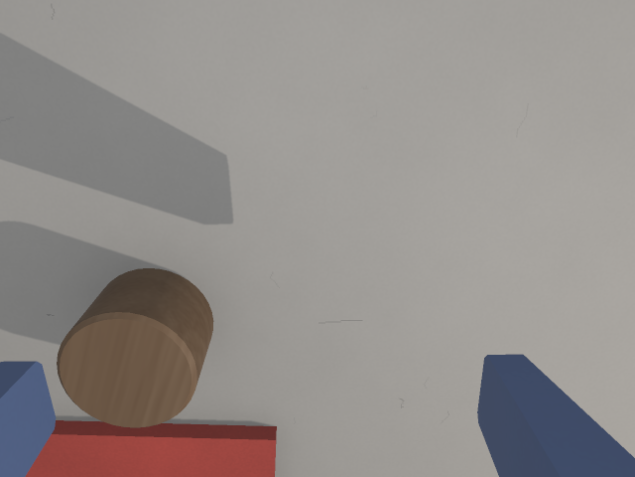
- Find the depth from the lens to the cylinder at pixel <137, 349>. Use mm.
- 103 millimeters
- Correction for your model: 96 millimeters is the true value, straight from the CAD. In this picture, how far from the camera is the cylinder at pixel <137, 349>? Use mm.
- 96 millimeters
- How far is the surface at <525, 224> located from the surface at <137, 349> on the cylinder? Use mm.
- 86 millimeters
